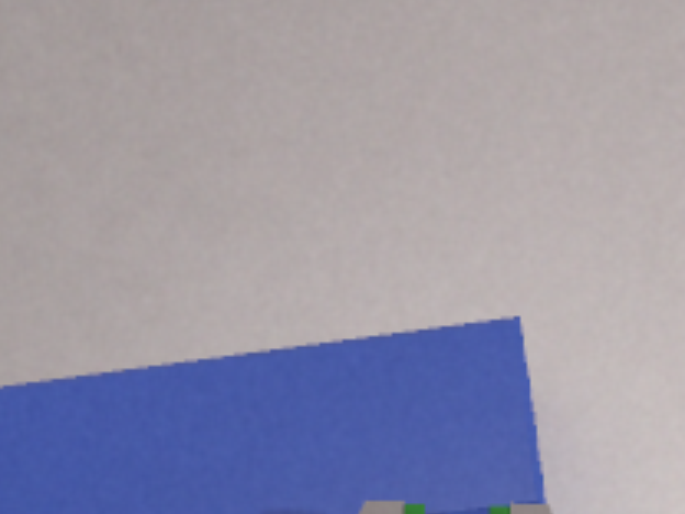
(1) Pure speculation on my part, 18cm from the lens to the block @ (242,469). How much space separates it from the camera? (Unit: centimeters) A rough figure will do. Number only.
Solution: 15
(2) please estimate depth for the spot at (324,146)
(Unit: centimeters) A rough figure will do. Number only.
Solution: 20
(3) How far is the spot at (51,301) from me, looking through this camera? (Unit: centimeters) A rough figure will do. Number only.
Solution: 20
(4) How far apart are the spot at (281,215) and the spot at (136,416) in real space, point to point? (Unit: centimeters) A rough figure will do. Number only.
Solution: 5
